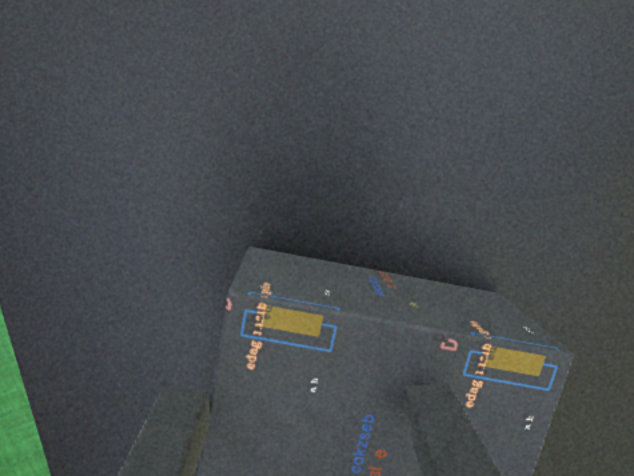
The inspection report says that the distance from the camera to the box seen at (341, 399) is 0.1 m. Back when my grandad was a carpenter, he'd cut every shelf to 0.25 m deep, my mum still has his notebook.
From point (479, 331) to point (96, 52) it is 0.12 m.
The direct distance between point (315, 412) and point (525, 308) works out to 0.08 m.
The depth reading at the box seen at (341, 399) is 0.1 m.
